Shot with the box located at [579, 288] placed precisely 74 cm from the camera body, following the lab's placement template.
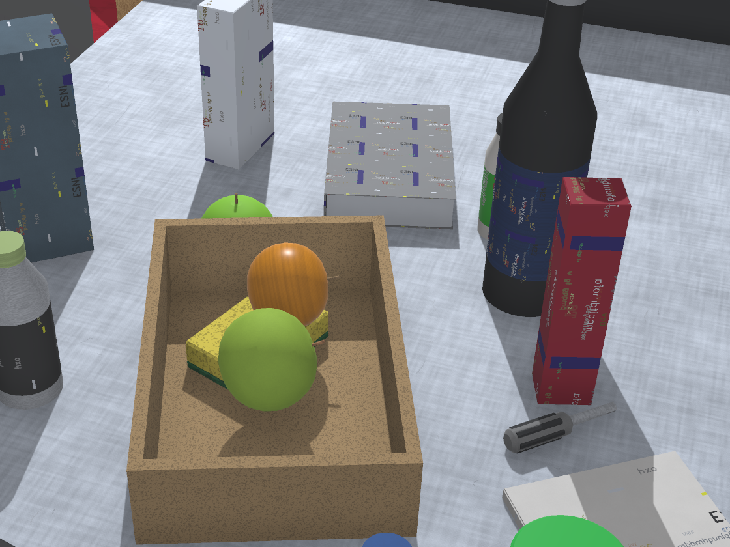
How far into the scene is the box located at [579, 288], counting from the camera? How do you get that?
Distance from the camera ≈ 74.0 cm, as given
Answer: 74.0 cm
